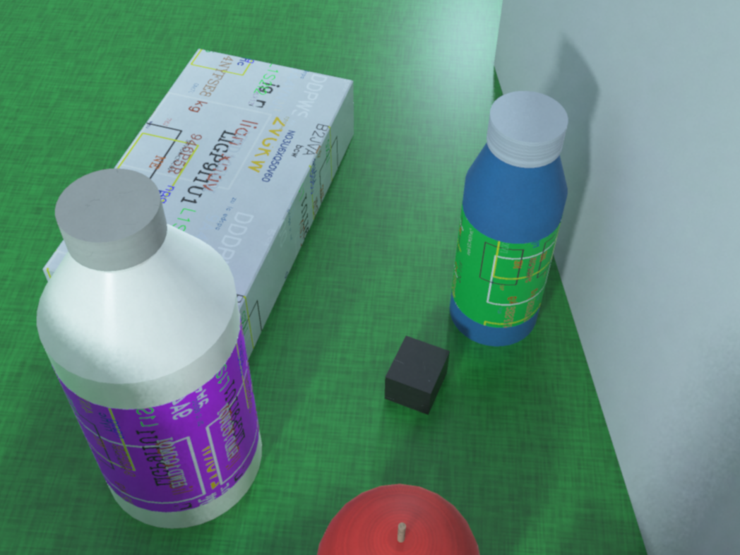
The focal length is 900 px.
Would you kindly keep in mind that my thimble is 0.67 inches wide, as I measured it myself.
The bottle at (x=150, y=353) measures 2.4 inches across.
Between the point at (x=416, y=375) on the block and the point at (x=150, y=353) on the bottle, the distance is 5.6 inches.
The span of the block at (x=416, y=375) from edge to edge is 0.9 inches.
